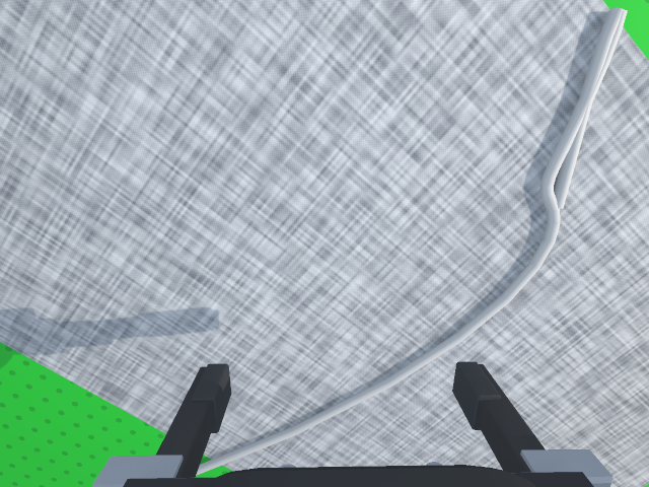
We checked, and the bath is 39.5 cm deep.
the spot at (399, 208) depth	18.5 cm
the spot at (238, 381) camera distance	22.3 cm
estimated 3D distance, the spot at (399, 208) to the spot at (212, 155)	10.4 cm
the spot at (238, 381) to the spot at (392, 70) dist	20.7 cm
